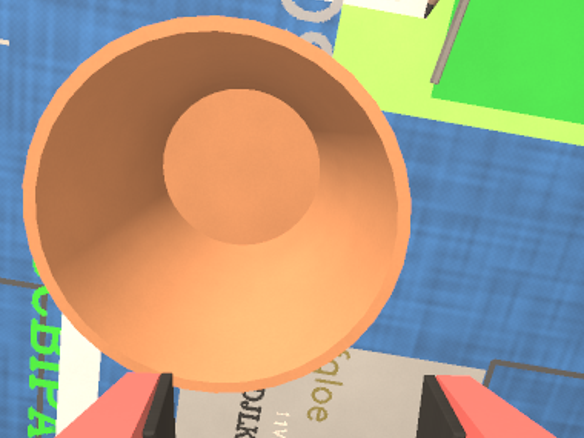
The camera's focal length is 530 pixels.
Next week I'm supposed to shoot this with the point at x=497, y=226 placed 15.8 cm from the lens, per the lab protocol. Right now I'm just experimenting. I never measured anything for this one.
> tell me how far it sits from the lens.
20.5 cm
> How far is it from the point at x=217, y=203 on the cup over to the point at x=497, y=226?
10.6 cm
